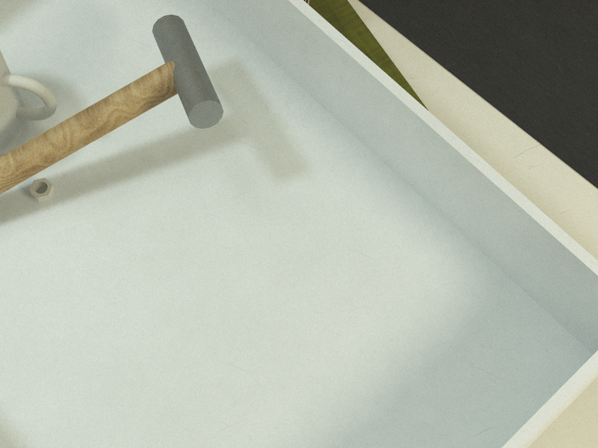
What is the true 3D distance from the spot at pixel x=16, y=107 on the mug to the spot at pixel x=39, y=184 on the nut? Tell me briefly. 2.6 in
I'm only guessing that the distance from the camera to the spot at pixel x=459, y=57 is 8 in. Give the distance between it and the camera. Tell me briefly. The depth is 80.3 in.
